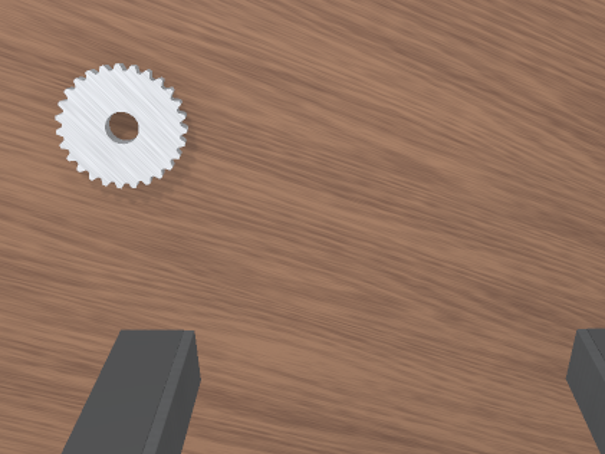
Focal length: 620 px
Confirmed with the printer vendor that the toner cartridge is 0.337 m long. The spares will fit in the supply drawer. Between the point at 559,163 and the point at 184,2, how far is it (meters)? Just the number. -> 0.197
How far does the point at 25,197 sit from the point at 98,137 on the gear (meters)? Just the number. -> 0.046
